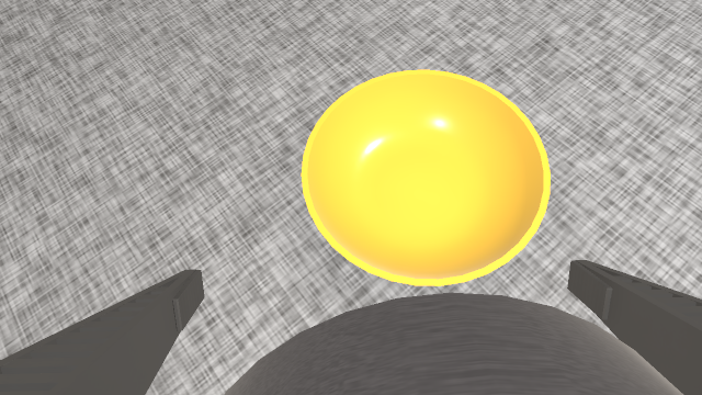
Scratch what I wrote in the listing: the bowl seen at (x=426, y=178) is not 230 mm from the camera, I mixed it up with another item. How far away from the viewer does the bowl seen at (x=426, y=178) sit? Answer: 221 mm
